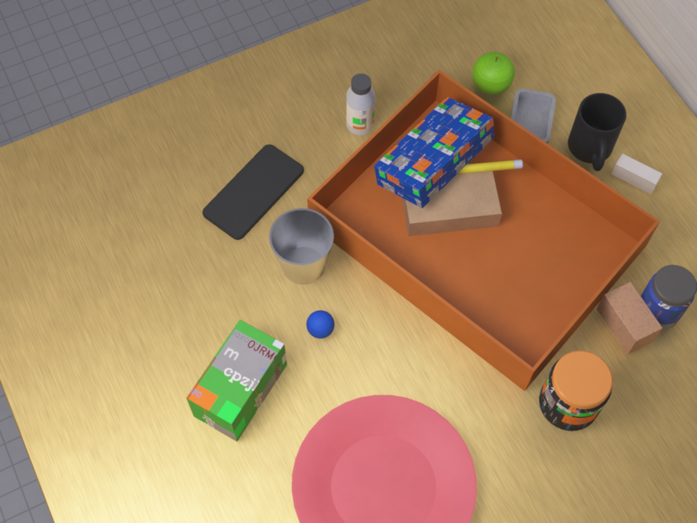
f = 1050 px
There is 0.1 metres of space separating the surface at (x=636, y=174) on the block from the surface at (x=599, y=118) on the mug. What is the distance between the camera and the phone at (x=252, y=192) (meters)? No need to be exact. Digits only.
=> 1.4
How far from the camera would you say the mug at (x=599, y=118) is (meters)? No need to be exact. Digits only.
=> 1.4
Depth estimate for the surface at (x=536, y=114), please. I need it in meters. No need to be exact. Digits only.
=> 1.5
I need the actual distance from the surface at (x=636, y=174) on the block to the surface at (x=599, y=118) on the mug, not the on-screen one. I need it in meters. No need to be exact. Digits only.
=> 0.1
